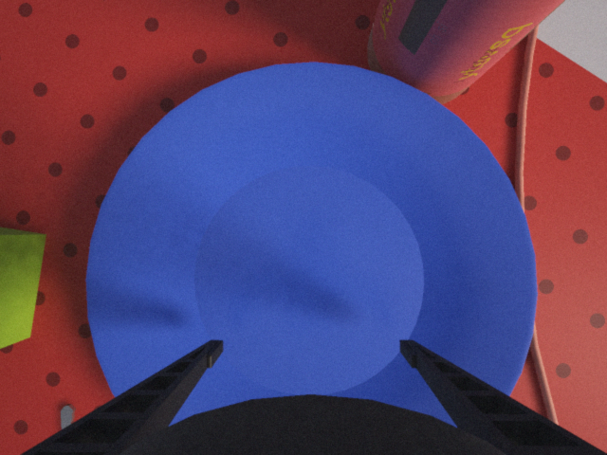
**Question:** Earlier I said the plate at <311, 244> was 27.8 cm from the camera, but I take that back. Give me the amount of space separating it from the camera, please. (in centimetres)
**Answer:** 17.4 cm

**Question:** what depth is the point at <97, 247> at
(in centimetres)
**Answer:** 15.7 cm

